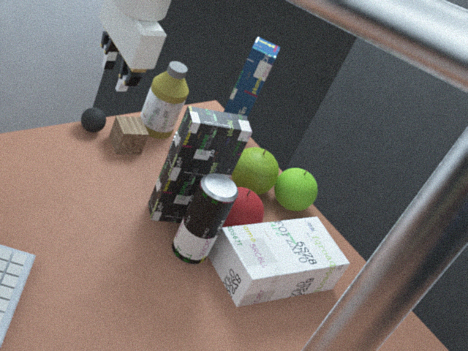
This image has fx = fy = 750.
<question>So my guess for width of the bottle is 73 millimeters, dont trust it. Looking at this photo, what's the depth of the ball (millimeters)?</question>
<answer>It's 1159 millimeters away.</answer>
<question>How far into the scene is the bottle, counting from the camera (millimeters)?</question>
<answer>The camera is 1190 millimeters from the bottle.</answer>
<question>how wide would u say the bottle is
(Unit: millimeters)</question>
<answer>Approximately 57 millimeters.</answer>
